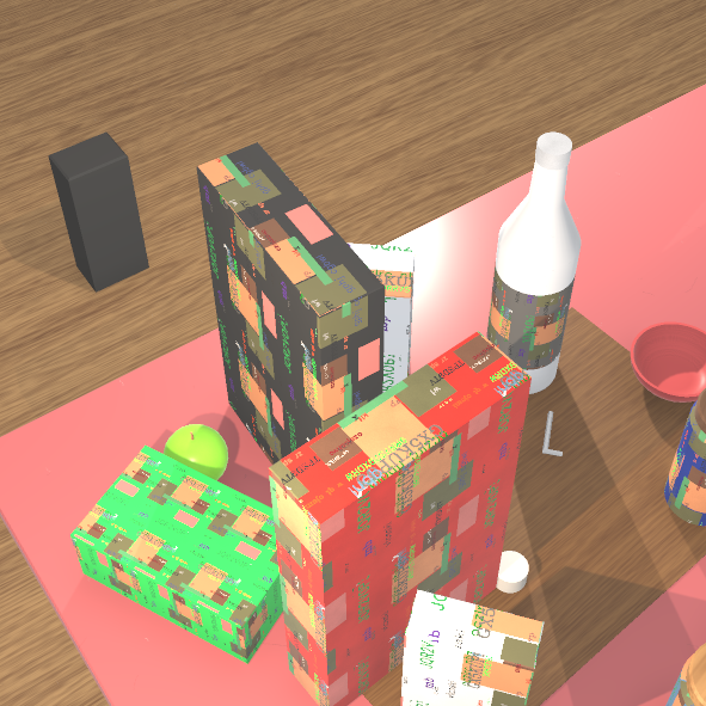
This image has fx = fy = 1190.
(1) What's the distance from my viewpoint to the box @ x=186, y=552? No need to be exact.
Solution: The depth is 102 centimeters.
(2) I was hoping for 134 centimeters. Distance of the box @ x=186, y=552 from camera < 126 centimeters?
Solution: yes
